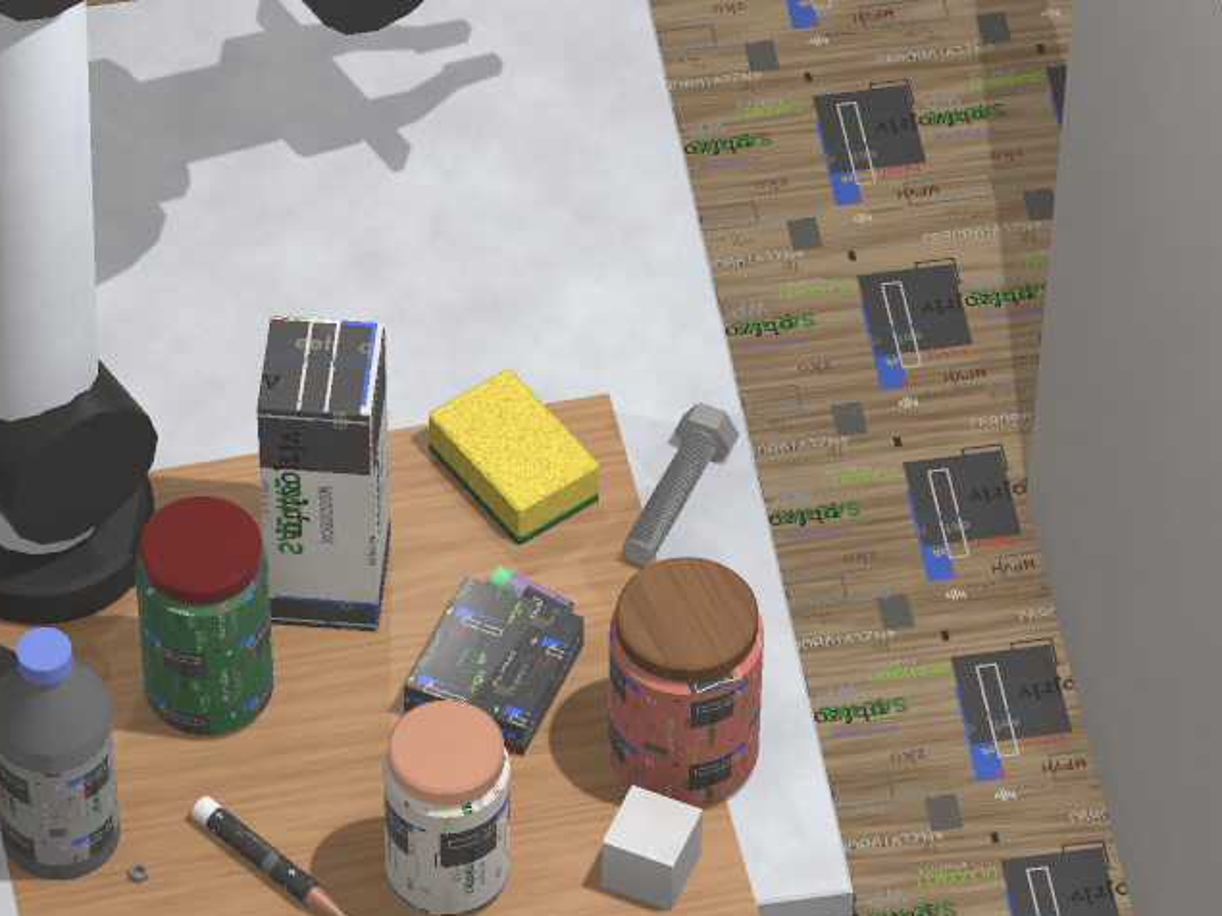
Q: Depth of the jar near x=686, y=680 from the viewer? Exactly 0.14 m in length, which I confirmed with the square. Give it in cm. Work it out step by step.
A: Real size ≈ 14.0 cm (given)
Edge pixels: (679, 800), (690, 556)
Size in the image = sqrt((690 - 679)^2 + (800 - 556)^2) = 244 px
Focal length ≈ 6900 px
Distance from the camera = focal length * real size / size in the image = 6900 * 14.0 / 244 = 395.9 cm
